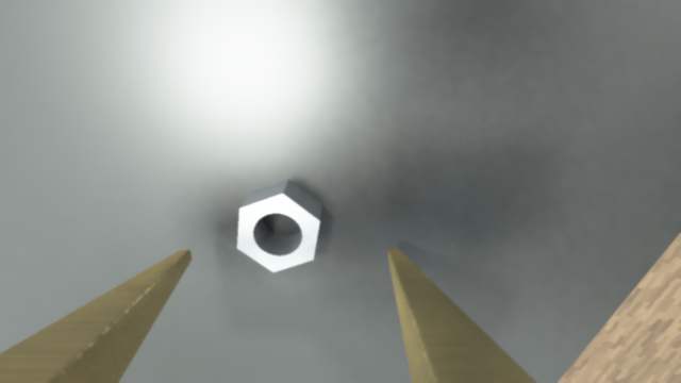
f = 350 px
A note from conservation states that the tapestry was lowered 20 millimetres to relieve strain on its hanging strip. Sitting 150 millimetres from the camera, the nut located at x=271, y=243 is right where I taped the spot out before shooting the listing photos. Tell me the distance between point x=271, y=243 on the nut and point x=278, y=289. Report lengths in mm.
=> 32 millimetres
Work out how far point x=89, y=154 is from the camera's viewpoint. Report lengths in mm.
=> 144 millimetres
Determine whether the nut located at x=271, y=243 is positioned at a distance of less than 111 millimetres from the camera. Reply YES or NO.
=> NO
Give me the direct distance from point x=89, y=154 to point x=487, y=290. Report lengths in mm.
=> 188 millimetres
